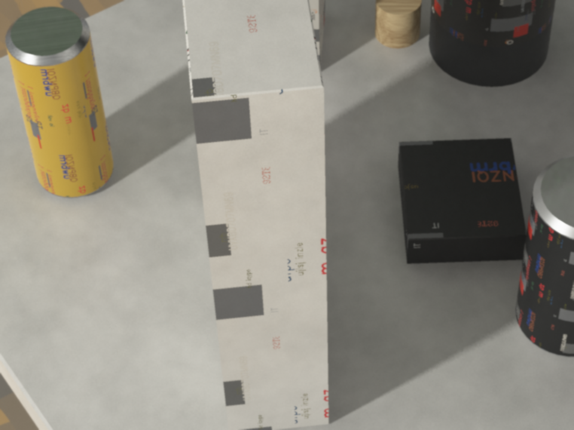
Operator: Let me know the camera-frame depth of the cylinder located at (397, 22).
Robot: Maybe 1.086 meters.
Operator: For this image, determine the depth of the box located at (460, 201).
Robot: 0.975 meters, roughly.
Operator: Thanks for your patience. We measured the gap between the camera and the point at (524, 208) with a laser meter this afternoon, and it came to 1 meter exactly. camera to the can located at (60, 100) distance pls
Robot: 0.941 meters from the camera.
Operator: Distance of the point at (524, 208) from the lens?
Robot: Based on your figure, 1 meter.
